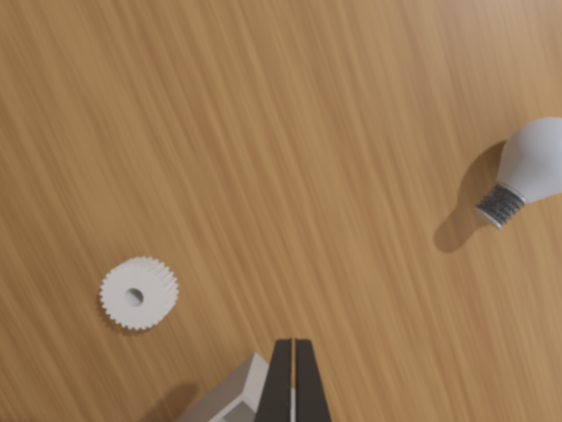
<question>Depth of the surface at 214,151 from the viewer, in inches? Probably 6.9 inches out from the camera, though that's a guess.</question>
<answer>7.8 inches</answer>
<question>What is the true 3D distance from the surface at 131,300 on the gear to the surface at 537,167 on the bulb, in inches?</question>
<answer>8.4 inches</answer>
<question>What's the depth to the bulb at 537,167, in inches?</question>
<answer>6 inches</answer>
